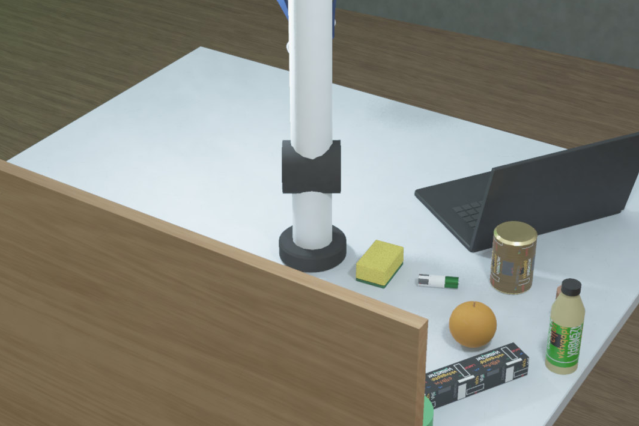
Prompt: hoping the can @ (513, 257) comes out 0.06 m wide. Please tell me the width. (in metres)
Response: 0.07 m.

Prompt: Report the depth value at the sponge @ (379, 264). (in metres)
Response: 2.13 m.

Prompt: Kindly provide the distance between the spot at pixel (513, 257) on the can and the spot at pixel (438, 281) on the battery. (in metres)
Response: 0.14 m.

